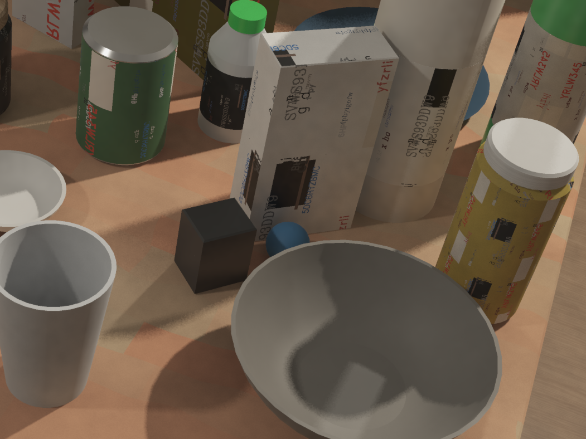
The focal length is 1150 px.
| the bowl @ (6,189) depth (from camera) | 35 inches |
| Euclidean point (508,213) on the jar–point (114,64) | 12.3 inches |
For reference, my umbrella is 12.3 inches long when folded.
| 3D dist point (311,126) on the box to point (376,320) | 5.9 inches |
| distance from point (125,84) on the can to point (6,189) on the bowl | 4.8 inches |
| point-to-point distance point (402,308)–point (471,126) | 11.1 inches |
